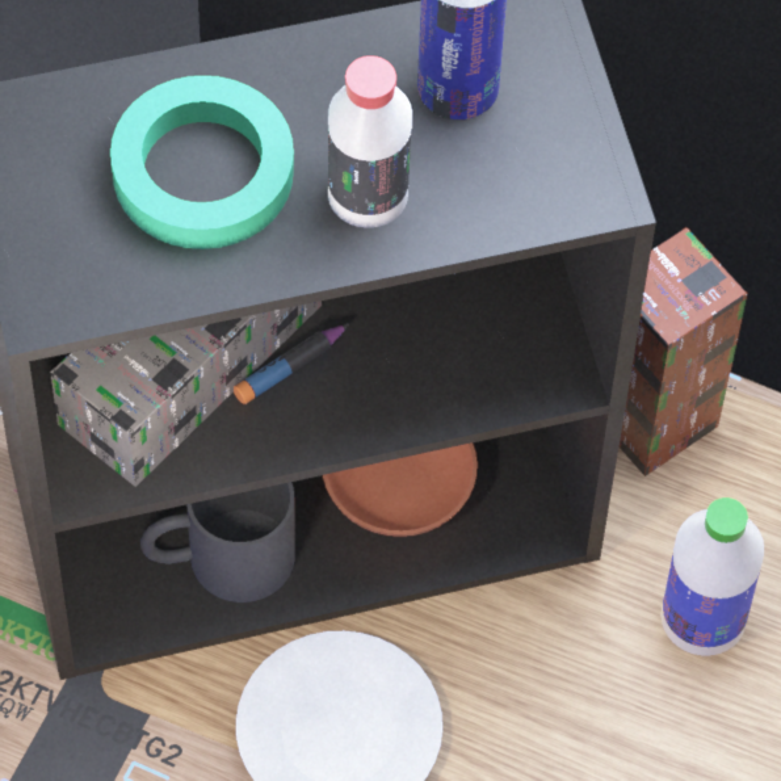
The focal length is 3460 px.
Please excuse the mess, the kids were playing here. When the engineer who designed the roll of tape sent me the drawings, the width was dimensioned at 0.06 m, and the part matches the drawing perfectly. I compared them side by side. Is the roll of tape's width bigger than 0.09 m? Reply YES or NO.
NO
